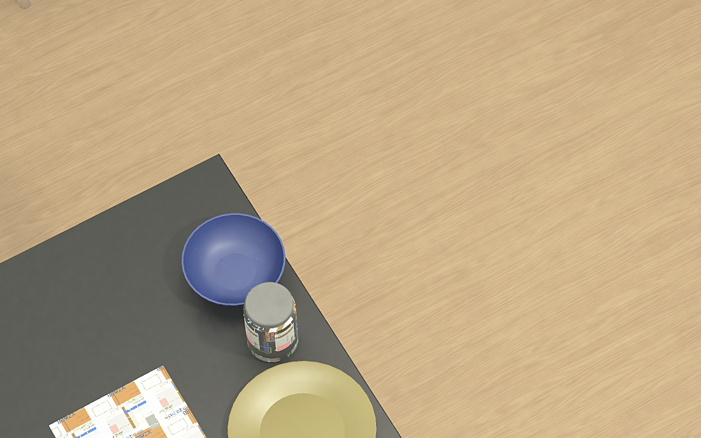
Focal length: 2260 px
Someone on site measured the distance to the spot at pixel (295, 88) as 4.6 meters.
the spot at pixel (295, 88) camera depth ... 4.6 meters
